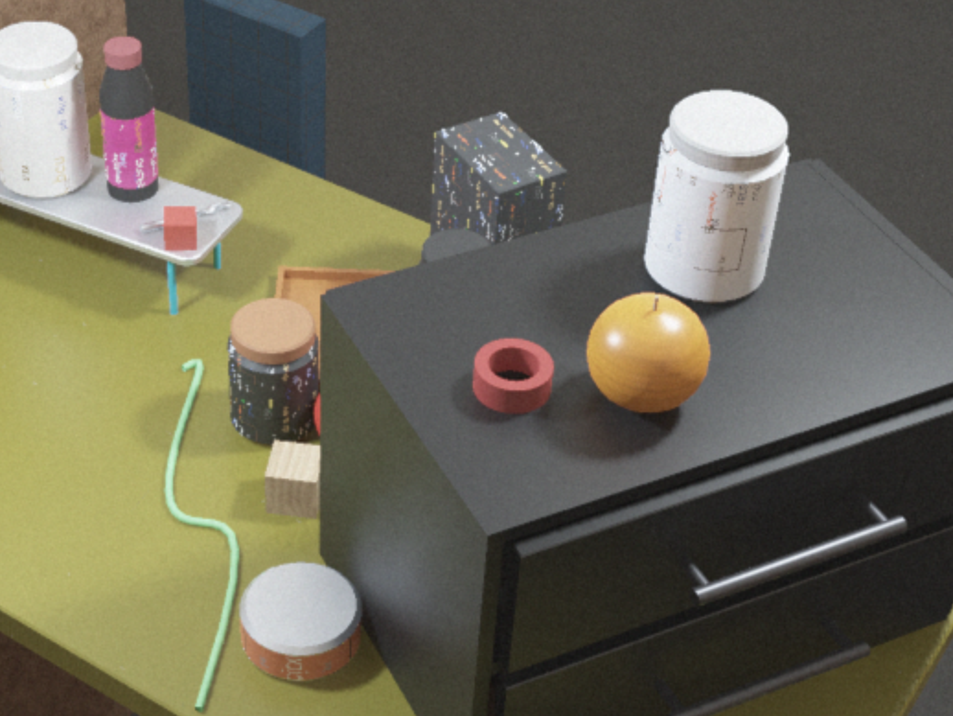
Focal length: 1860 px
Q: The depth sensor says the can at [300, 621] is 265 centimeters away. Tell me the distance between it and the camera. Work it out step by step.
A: Distance: about 265.0 cm (from the question)
There's nothing to calculate: the depth is 265.0 cm.
